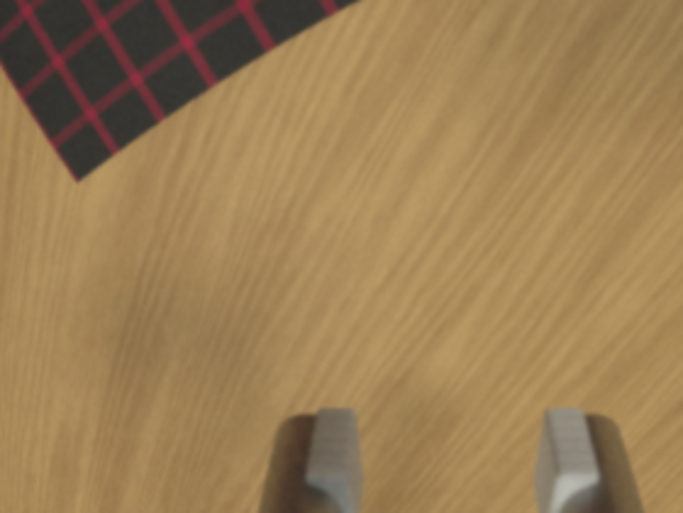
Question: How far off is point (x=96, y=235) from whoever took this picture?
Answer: That's 20 cm.

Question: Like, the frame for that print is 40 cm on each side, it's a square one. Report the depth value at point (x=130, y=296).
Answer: About 20.9 cm from the camera.

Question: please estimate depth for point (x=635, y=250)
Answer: Approximately 17.4 cm.

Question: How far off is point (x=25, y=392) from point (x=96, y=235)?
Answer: Somewhere around 9 cm.

